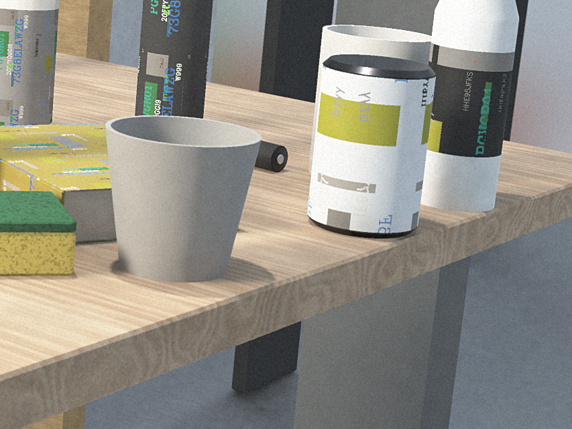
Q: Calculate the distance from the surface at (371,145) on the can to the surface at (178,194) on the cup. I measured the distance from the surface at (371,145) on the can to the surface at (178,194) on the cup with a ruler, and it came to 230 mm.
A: 230 mm
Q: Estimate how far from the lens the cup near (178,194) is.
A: 1002 mm
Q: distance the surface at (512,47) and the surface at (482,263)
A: 3951 mm
